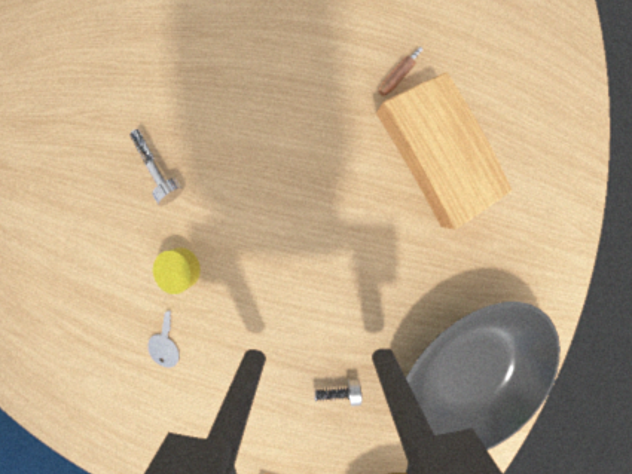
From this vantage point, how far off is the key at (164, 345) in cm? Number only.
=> 19
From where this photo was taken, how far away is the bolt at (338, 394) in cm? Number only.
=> 18.3
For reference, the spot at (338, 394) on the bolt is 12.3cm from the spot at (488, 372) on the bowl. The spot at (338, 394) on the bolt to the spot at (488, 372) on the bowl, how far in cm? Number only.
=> 12.3
